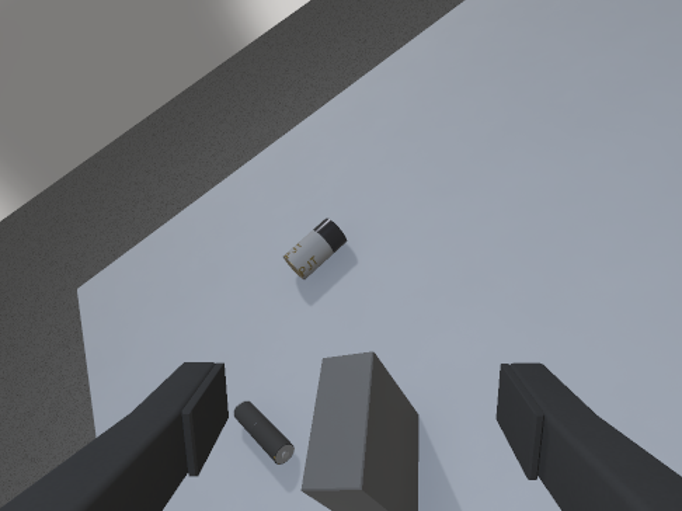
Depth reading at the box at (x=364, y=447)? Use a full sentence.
Seen from the camera, the box at (x=364, y=447) lies at a depth of 23.5 centimetres.

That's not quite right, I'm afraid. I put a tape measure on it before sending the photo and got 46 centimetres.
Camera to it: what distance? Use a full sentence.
Seen from the camera, the box at (x=364, y=447) lies at a depth of 46 centimetres.

